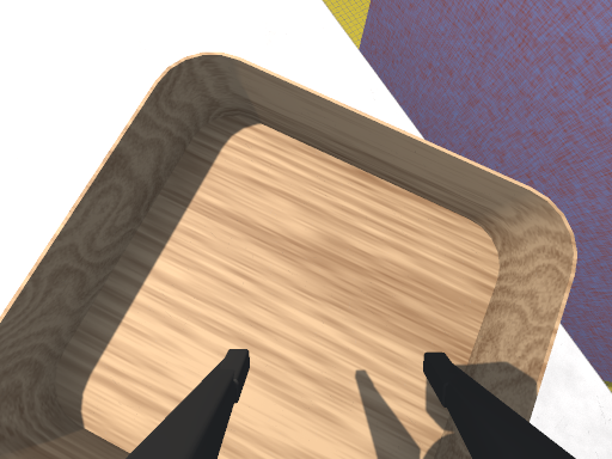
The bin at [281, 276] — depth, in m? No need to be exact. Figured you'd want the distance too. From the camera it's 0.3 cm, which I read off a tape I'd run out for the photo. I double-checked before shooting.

It looks closer to 0.3 m, so I'd double-check that 0.3 cm.

